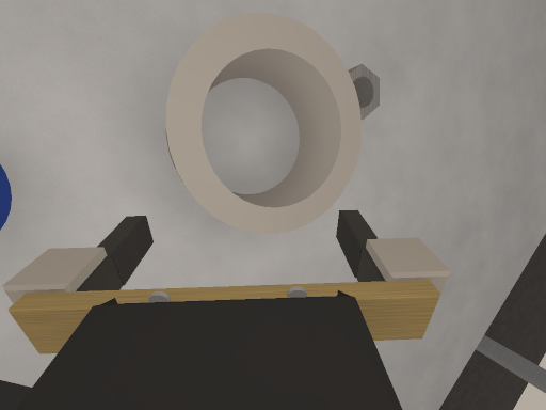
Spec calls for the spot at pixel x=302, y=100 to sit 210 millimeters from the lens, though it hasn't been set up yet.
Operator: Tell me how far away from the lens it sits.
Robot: 158 millimeters
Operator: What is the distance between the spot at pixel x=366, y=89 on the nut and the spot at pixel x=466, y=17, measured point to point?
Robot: 142 millimeters
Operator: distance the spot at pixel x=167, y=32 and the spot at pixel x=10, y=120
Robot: 90 millimeters
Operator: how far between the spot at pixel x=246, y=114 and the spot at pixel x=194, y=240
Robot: 91 millimeters
